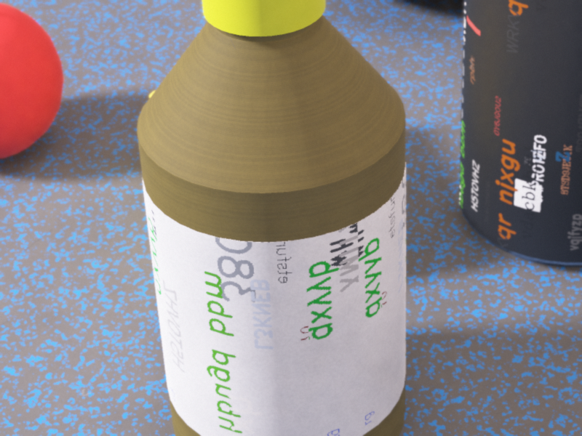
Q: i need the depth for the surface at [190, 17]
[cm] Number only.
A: 64.8
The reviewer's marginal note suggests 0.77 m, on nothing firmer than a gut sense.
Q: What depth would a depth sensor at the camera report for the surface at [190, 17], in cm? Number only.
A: 64.8
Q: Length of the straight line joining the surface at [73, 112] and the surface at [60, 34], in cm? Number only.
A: 6.7
